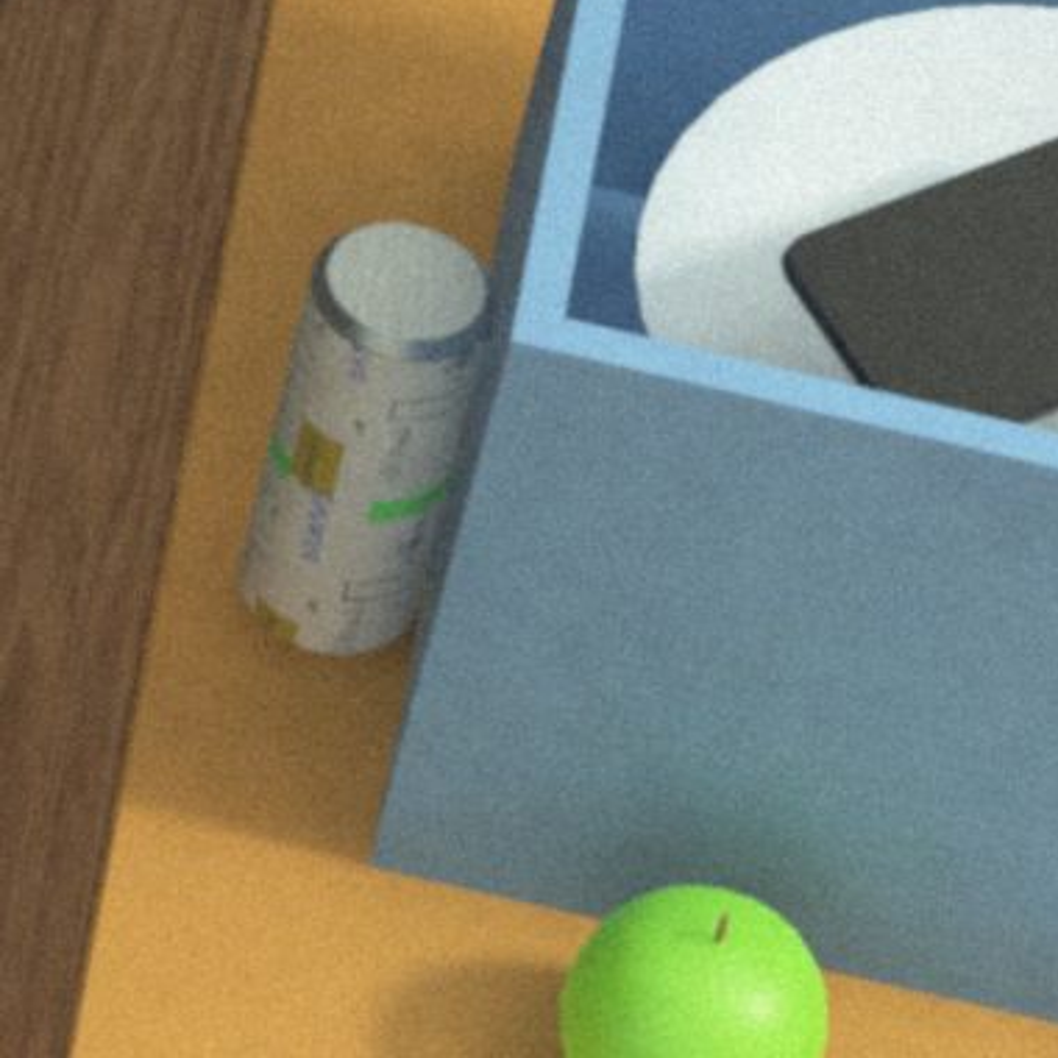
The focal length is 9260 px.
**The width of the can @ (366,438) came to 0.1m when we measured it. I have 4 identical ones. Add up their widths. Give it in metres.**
0.4

